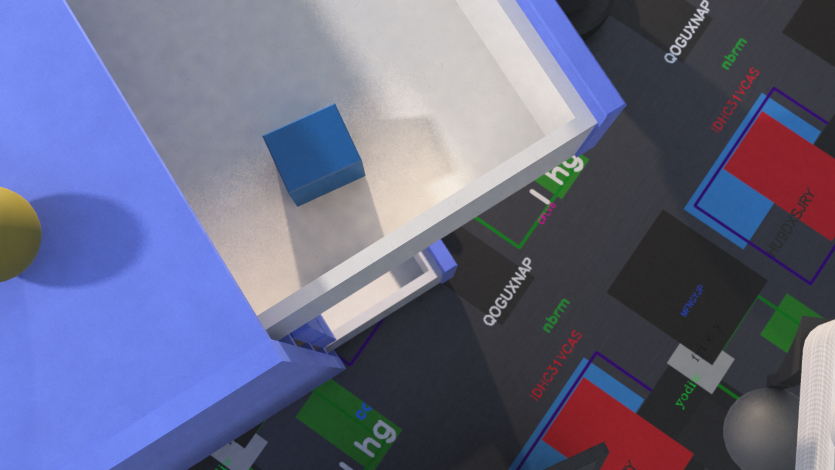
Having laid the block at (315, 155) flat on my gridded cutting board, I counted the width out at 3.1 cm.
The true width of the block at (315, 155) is 3.1 cm.
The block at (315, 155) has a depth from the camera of 38.3 cm.
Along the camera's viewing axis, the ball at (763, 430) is 43.2 cm out.
